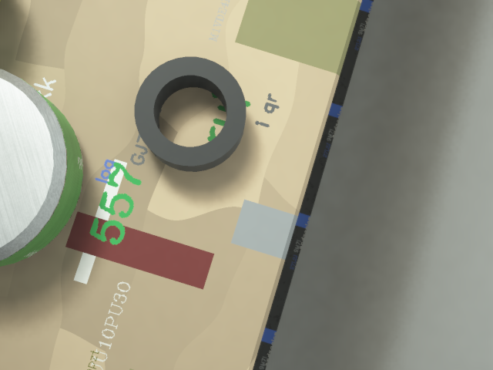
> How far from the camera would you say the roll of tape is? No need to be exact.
25 centimeters
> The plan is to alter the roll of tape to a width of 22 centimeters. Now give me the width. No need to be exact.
5 centimeters
